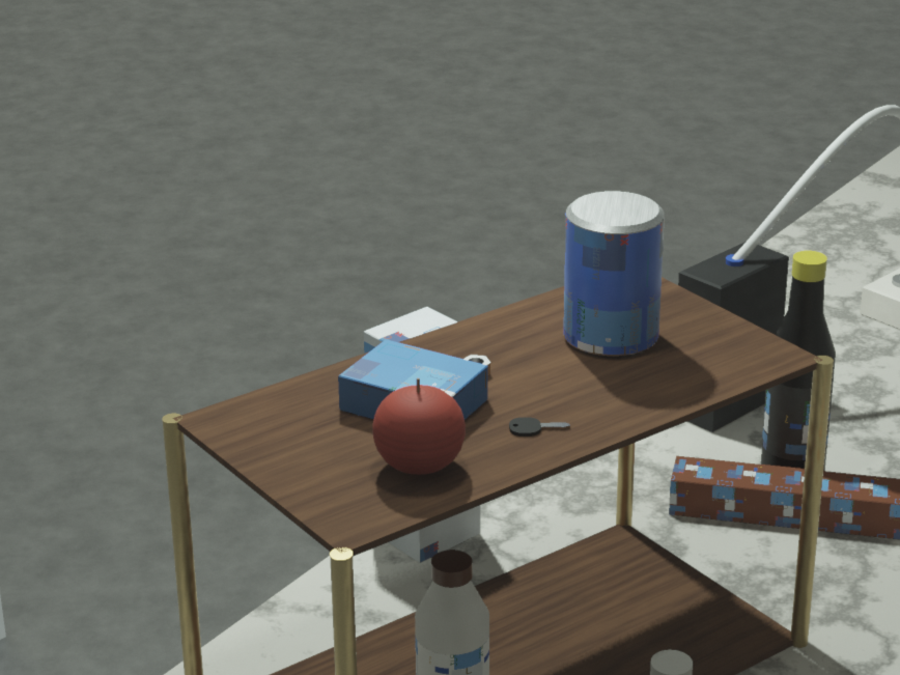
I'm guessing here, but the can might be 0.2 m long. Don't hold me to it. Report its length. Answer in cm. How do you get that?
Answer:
Distance from the camera: about 147.7 cm
Edge pixels: (609, 357), (616, 192)
Apparent size = sqrt((616 - 609)^2 + (357 - 192)^2) = 165 px
Focal length: about 1950 px
Actual size = distance from the camera * apparent size / focal length = 147.7 * 165 / 1950 = 12.5 cm
